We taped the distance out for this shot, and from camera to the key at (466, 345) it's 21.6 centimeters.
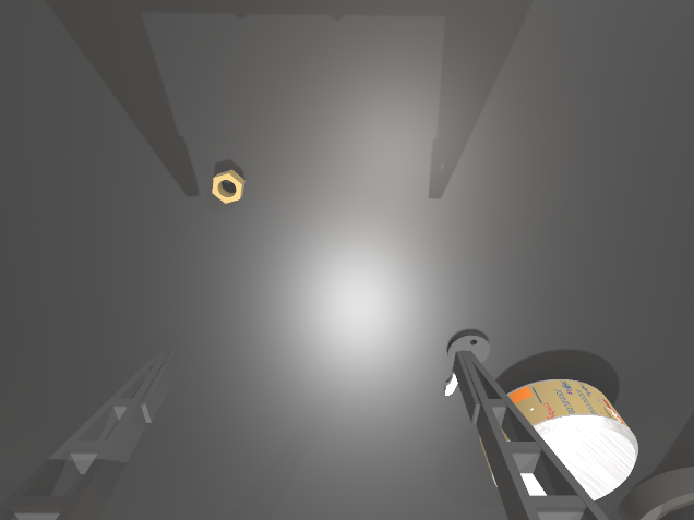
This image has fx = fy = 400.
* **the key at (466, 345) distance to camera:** 21.6 centimeters.
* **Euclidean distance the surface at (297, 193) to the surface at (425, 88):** 6.9 centimeters.
